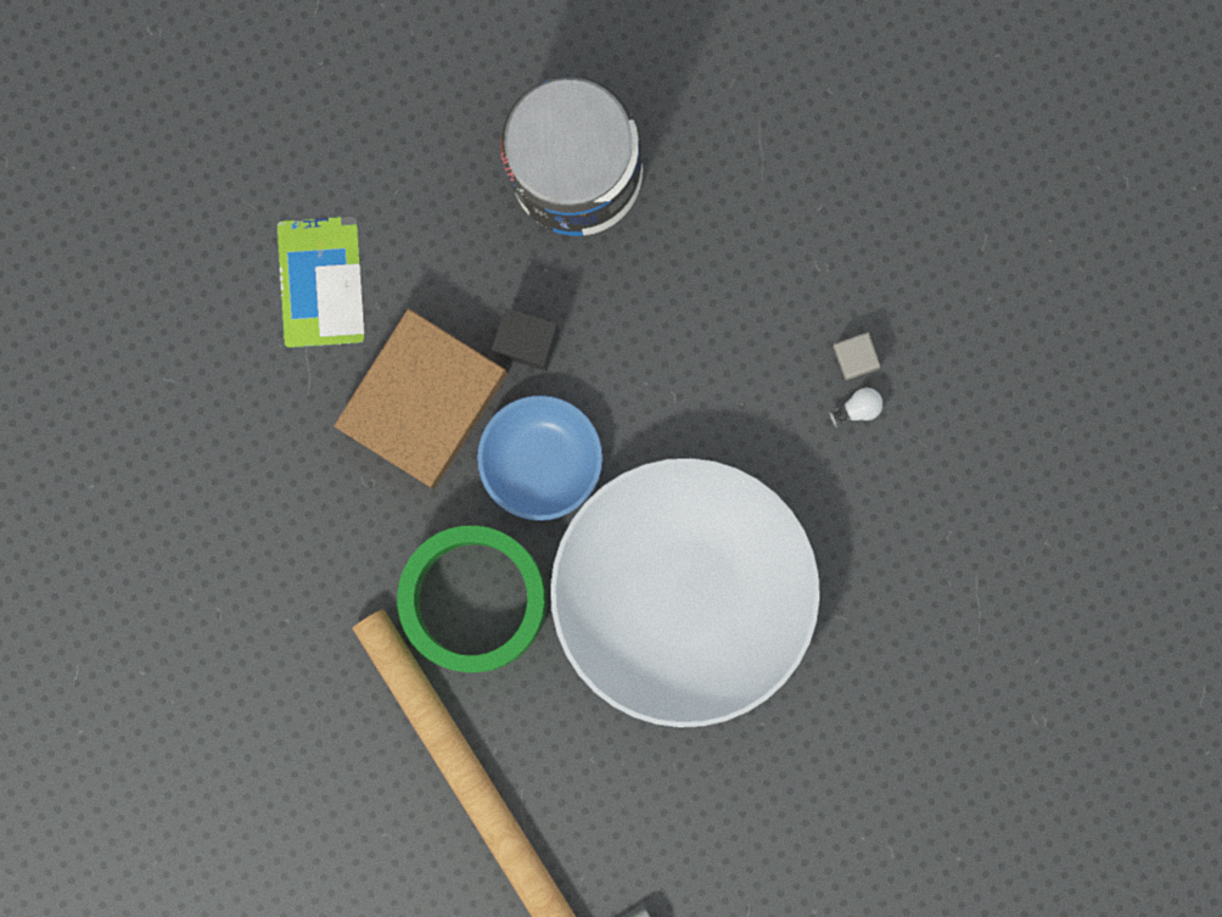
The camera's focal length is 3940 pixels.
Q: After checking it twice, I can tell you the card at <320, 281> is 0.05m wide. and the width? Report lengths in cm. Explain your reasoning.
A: True size = 5.0 cm (as stated)
Answer: 5.0 cm
